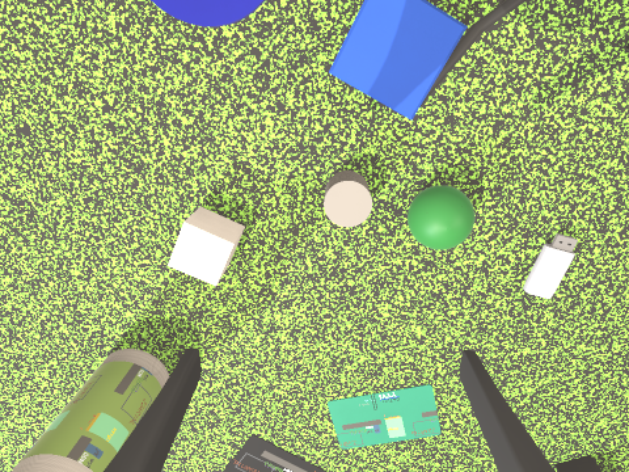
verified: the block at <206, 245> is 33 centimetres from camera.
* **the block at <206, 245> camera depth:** 33 centimetres.
